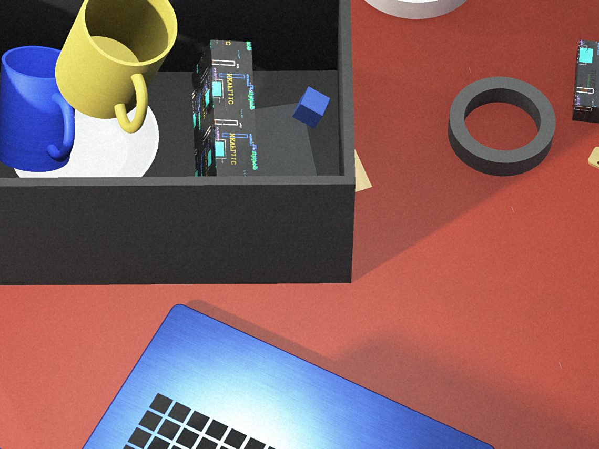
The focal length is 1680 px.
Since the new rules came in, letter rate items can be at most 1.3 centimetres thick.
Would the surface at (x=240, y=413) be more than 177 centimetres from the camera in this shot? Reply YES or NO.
NO.
